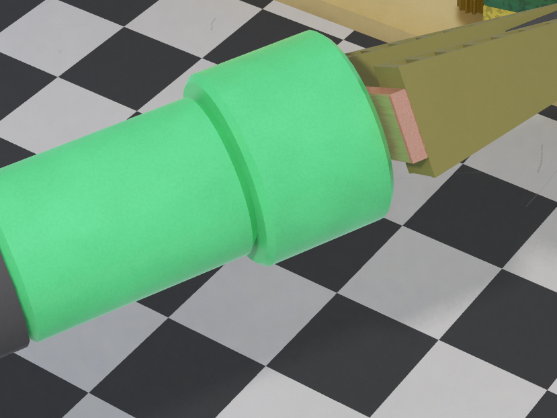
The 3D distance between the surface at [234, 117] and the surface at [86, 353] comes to 34 centimetres.
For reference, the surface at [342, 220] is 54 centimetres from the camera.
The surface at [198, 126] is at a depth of 53 centimetres.
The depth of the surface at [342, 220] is 54 centimetres.
